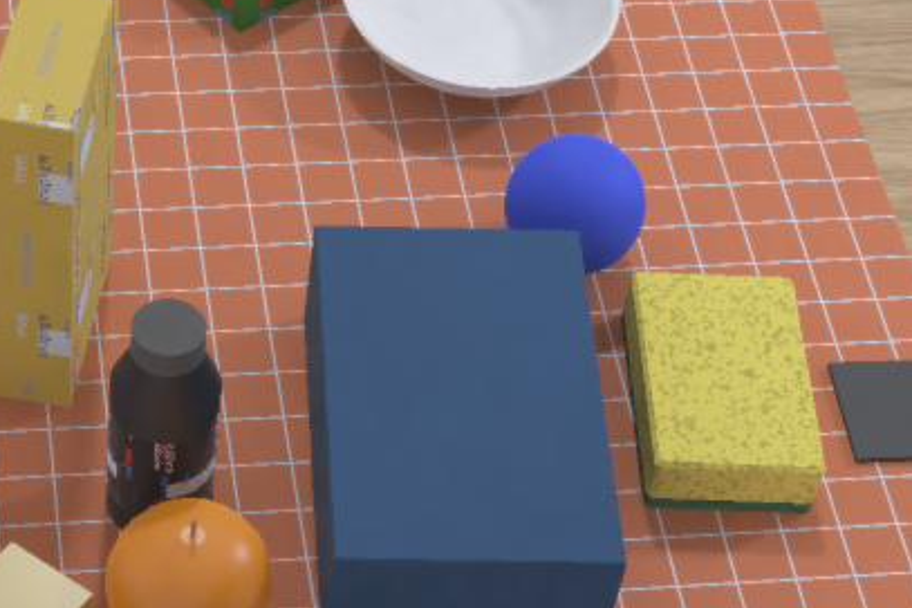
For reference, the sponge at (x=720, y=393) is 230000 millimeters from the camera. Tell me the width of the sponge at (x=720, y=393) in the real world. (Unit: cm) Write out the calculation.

230000 millimeters can't be right, so I'll go by the picture.
Depth ≈ 114.2 cm
Opposite edges: (633, 403), (809, 381)
Apparent size = √((809 - 633)² + (403 - 381)²) = 177 px
Focal length ≈ 2620 px
Actual size = depth · apparent size / focal length = 114.2 · 177 / 2620 = 7.7 cm
